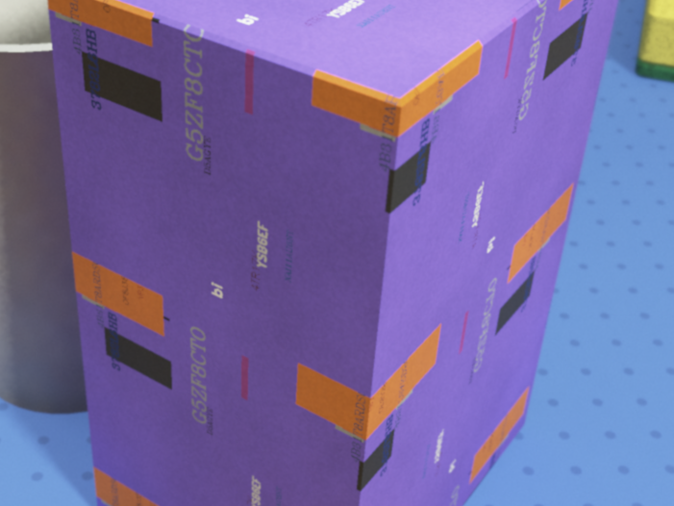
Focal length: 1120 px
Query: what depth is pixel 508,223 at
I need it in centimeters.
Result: 21.4 centimeters
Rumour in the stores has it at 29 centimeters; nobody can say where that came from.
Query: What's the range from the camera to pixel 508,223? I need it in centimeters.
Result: 21.4 centimeters
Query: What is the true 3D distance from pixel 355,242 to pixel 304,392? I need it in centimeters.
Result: 3.6 centimeters
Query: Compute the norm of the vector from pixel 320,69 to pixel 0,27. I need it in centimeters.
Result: 14.5 centimeters
